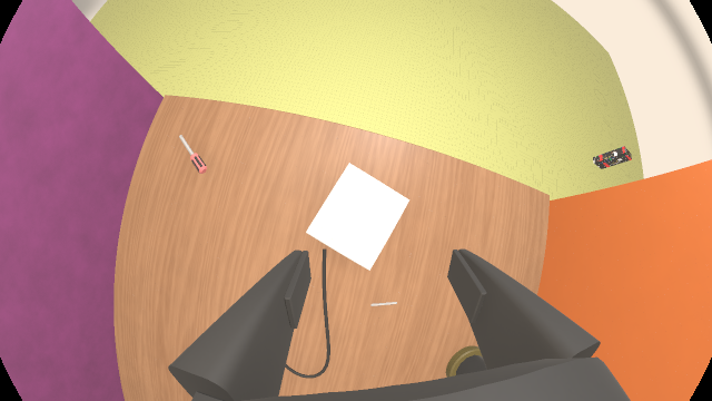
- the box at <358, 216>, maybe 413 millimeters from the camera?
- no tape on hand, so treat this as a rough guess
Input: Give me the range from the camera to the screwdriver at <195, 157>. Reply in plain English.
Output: The camera sees the screwdriver at <195, 157> at a depth of 356 millimeters.
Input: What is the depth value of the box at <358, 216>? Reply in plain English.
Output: The distance between the lens and the box at <358, 216> is 306 millimeters.
